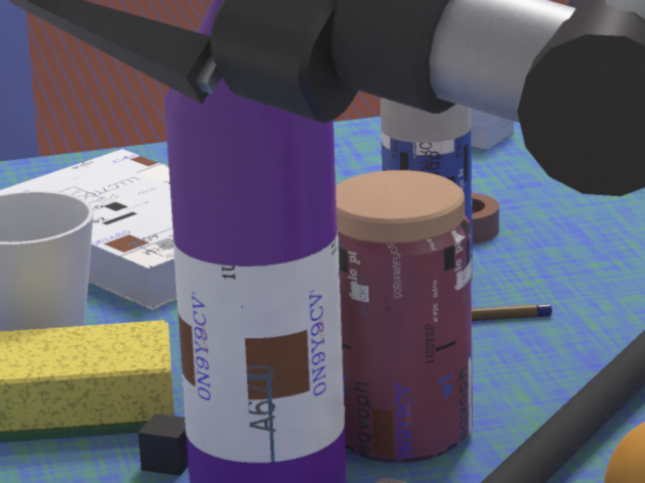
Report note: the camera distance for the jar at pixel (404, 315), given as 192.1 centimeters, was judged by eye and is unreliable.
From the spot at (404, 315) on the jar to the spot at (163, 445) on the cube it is 15.8 centimeters.
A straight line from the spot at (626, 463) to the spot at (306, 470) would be 17.8 centimeters long.
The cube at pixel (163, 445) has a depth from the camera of 128.9 centimeters.
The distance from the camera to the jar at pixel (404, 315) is 125.6 centimeters.
